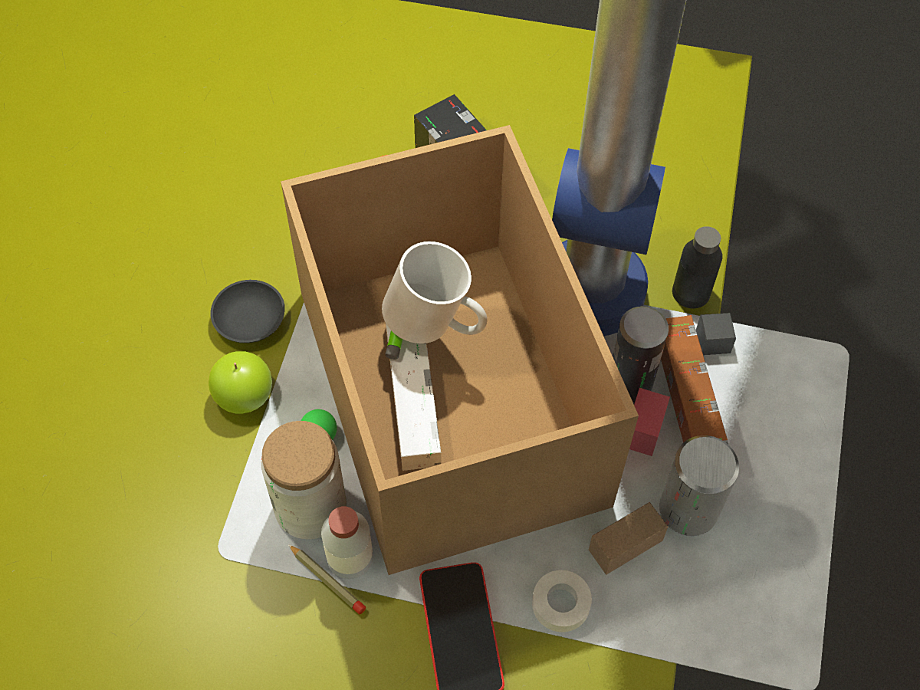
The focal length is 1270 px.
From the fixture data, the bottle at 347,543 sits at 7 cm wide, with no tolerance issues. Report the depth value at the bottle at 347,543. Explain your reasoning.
True span = 7.0 cm (from the question)
Opposite edges: (323, 547), (370, 538)
Span in pixels = √((370 − 323)² + (547 − 538)²) = 48 px
Distance = focal length × true span ÷ span in pixels = 1270 × 7.0 ÷ 48 = 185.2 cm
